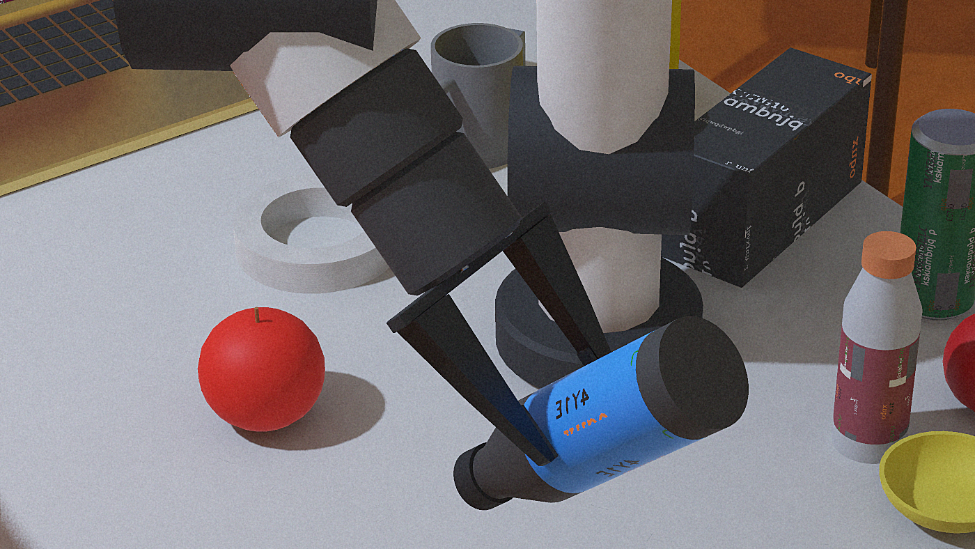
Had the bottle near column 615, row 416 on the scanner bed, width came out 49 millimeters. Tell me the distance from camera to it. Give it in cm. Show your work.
Actual size = 4.9 cm (as stated)
Edges: (573, 372), (624, 473)
Size in the image = √((624 - 573)² + (473 - 372)²) = 113 px
Focal length ≈ 2250 px
Distance = focal length · actual size / size in the image = 2250 · 4.9 / 113 = 97.6 cm
